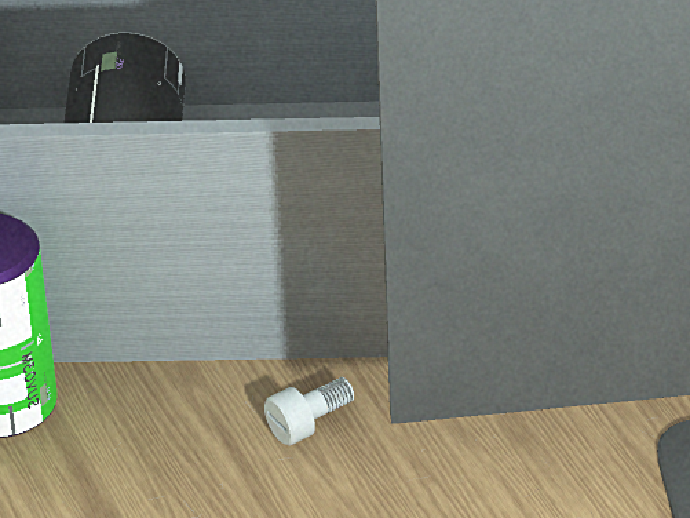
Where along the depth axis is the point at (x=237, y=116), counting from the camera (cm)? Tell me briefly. 215 cm, roughly.
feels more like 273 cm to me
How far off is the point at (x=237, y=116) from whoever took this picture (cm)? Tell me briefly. The point at (x=237, y=116) sits about 215 cm away.
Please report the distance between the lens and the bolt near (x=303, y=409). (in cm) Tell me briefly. Maybe 190 cm.
